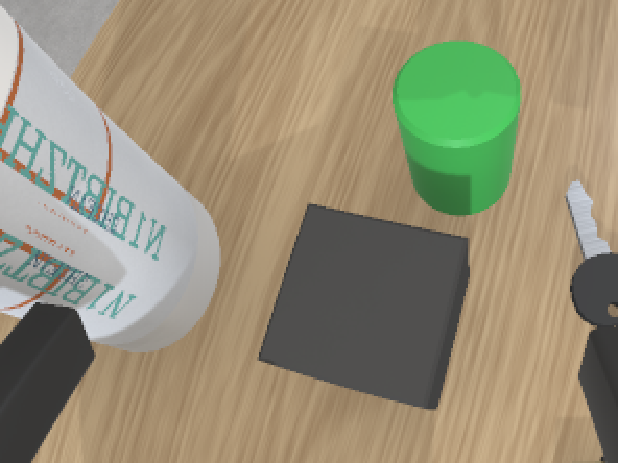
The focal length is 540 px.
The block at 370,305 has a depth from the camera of 10.7 centimeters.
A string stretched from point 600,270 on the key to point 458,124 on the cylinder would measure 5.8 centimeters.
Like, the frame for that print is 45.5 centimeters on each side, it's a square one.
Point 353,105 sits 16.6 centimeters from the camera.
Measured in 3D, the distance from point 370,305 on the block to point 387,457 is 4.9 centimeters.
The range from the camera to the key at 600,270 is 12.5 centimeters.
